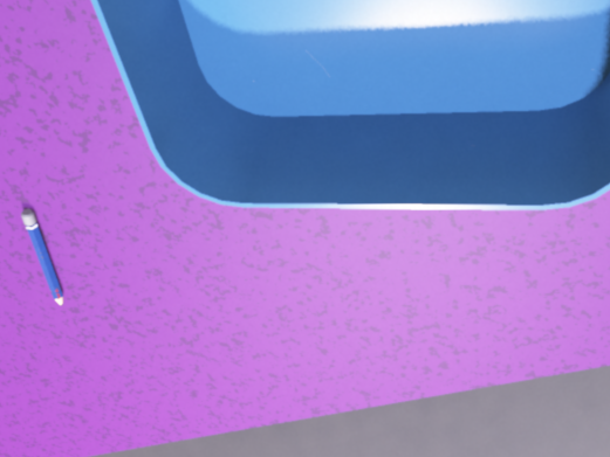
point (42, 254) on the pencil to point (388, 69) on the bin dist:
265 mm
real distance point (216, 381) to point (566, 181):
343 mm
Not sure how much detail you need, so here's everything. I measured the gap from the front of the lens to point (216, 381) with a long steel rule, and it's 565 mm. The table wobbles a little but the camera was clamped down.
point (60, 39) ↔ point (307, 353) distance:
262 mm
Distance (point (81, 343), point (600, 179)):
406 mm
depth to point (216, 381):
565 mm
